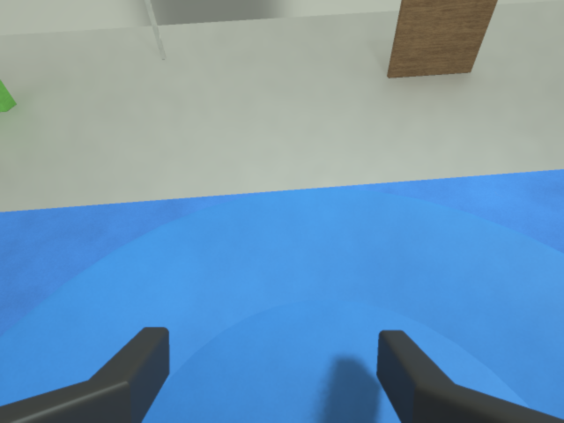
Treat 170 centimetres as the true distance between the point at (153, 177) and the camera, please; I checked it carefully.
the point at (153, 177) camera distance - 170 centimetres
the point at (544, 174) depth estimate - 23.8 centimetres
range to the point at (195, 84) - 272.8 centimetres
